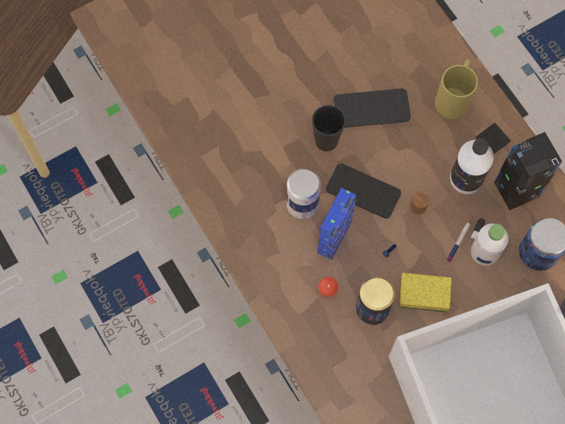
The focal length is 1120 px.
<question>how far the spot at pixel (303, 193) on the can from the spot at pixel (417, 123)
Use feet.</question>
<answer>Around 1.1 feet</answer>
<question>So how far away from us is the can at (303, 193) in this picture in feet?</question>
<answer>Around 7.1 feet</answer>
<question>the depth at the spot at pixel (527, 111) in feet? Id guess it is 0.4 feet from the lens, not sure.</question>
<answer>Around 10.6 feet</answer>
